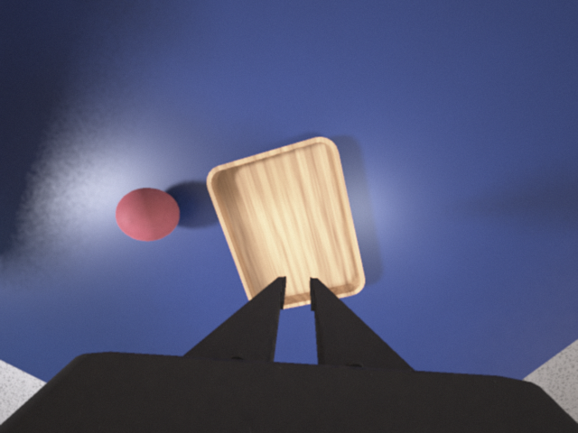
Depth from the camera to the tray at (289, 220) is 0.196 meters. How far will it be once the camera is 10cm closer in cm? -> It works out to 9.6cm.
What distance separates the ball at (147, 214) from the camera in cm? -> That's 16.1cm.
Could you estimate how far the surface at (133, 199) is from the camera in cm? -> 16.1cm from the camera.
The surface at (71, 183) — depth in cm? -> The camera is 20.1cm from the surface at (71, 183).
